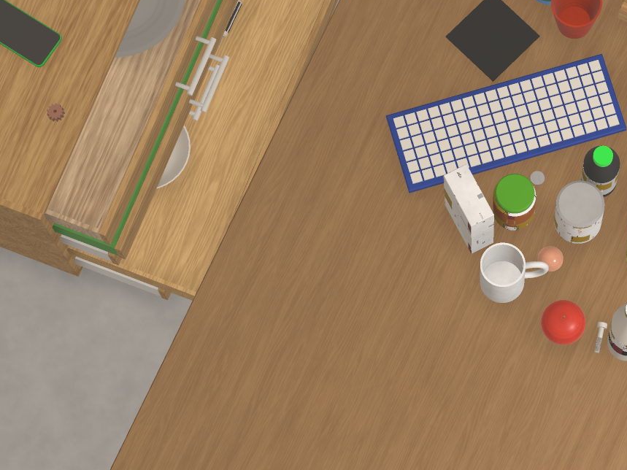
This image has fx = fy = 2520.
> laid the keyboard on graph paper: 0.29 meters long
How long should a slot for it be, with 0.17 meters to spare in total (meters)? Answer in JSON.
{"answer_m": 0.46}
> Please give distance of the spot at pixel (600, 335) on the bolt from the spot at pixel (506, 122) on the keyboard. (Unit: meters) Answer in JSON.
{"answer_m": 0.3}
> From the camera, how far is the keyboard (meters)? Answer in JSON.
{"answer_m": 3.23}
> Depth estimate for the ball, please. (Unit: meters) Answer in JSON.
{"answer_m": 3.16}
